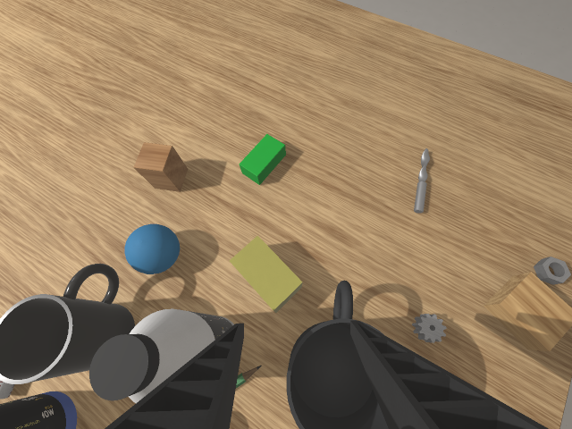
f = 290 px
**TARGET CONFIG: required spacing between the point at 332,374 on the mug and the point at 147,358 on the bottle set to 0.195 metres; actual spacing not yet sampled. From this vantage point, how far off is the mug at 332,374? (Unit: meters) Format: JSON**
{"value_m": 0.294}

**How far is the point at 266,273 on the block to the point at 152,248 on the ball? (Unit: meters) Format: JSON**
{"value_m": 0.122}

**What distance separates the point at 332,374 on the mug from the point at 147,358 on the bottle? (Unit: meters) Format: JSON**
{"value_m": 0.21}

